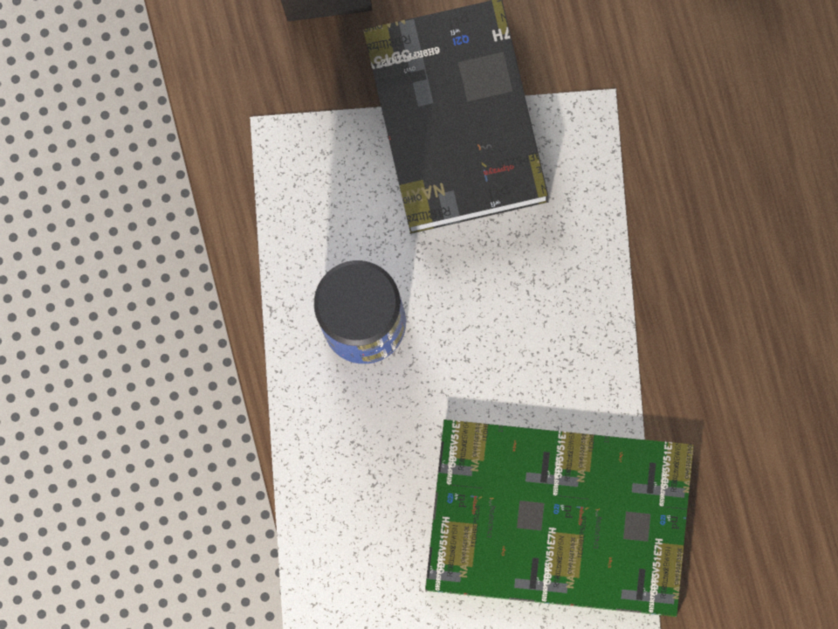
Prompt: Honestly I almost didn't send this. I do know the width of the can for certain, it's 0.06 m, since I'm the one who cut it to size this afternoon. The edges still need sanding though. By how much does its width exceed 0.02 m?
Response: That comes to 0.04 m.

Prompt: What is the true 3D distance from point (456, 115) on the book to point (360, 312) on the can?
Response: It comes to 0.18 m.

